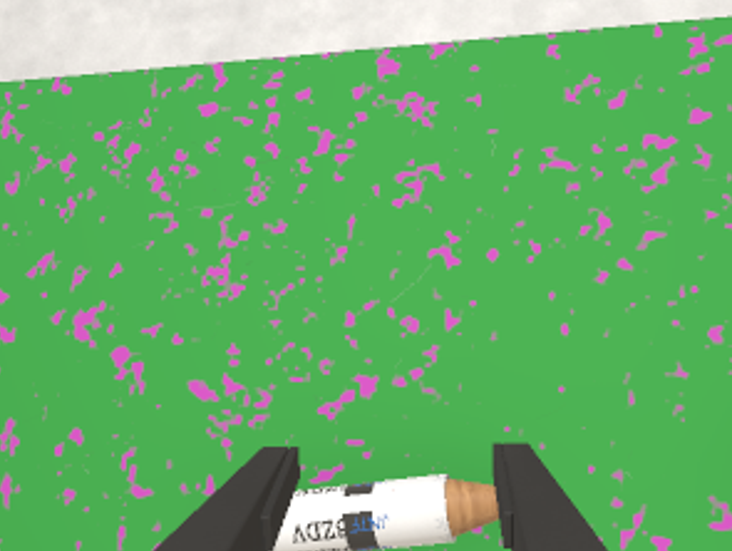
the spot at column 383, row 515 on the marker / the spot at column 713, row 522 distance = 9 centimetres
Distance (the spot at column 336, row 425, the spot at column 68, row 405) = 9 centimetres
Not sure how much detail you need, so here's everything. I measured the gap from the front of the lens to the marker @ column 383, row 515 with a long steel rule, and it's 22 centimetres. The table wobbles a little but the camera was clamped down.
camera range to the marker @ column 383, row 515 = 22 centimetres
